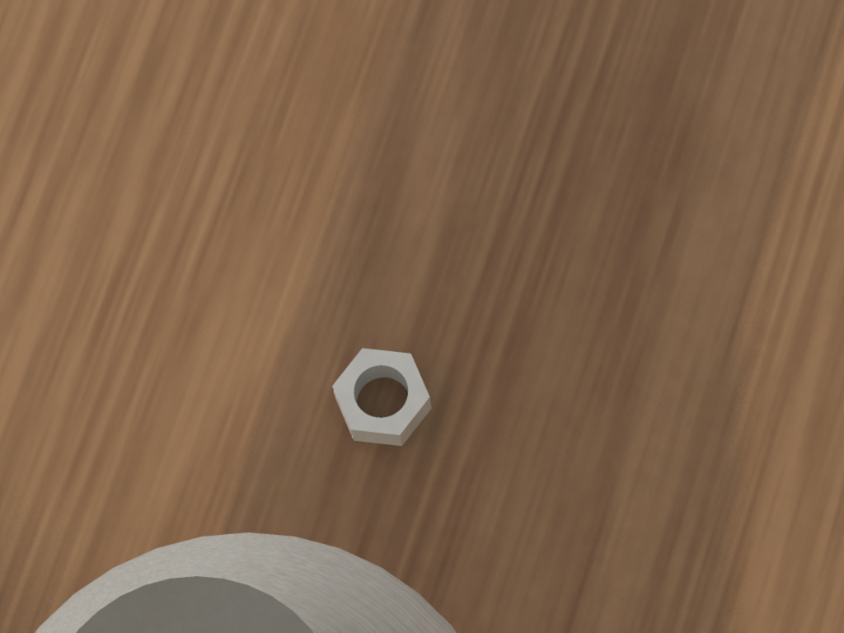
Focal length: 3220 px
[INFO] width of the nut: 1.3 cm.
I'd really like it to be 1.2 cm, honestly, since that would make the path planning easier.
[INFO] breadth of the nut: 1.3 cm.
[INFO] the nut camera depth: 48.8 cm.
